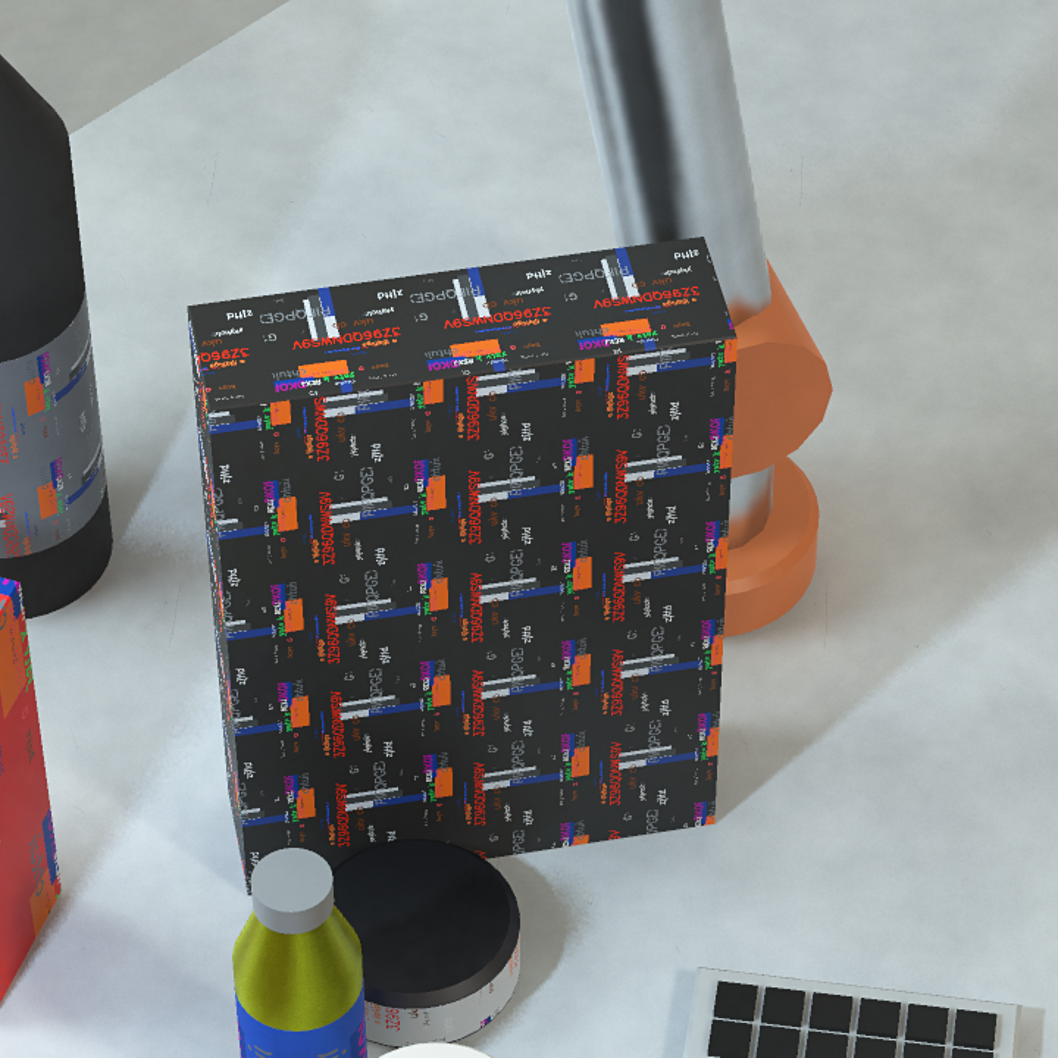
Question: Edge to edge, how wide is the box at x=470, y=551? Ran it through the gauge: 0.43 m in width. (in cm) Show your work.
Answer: Physical size = 43.0 cm (your figure)
There's nothing to calculate: the width is 43.0 cm.
